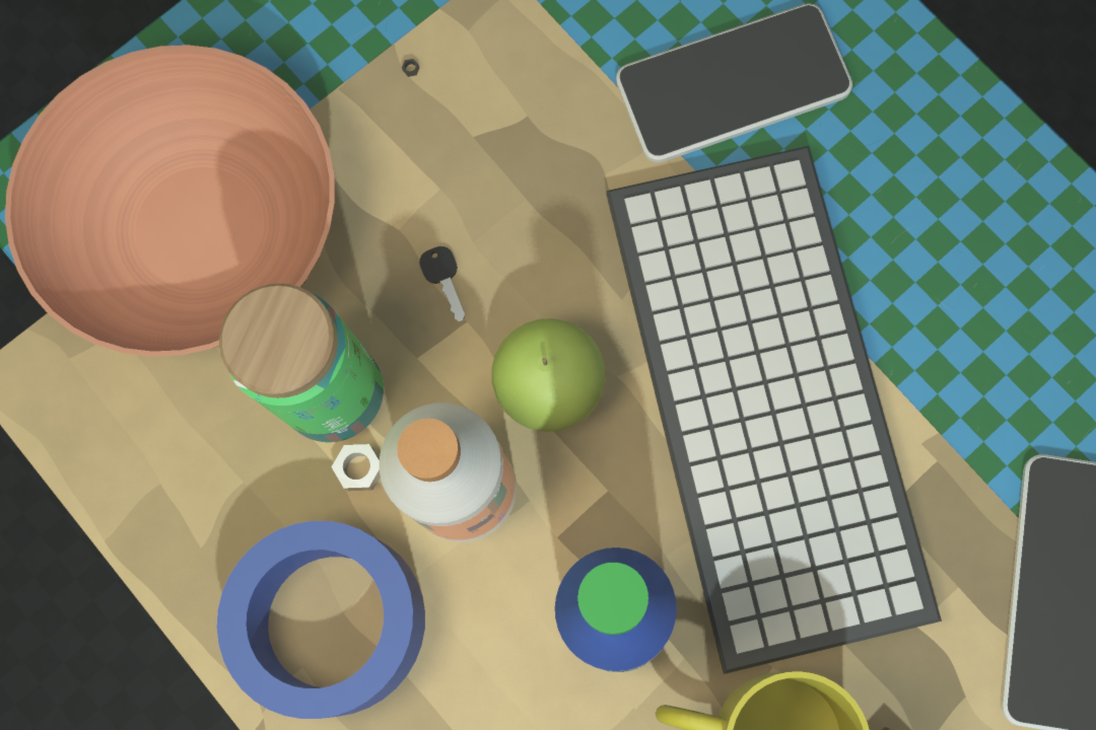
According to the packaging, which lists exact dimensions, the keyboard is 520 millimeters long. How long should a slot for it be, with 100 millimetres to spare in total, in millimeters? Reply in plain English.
It works out to 620 millimetres.

